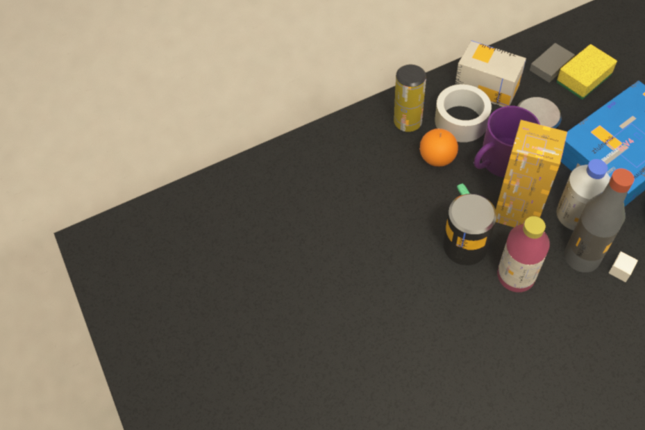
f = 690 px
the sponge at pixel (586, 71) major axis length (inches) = 4.3
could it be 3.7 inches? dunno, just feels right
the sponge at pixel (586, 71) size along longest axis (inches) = 4.3
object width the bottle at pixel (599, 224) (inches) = 2.3
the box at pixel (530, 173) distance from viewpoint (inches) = 41.5
